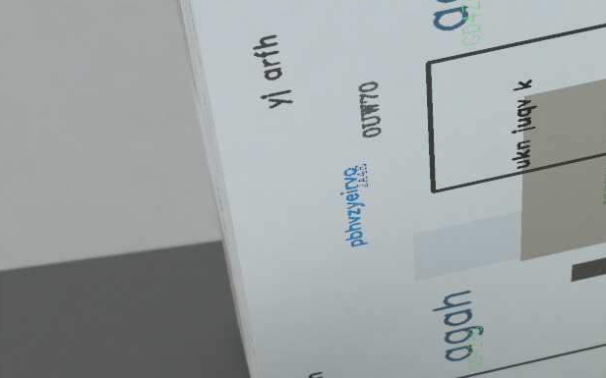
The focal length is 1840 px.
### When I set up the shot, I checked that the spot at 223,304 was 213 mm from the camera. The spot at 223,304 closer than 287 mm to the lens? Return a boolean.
True

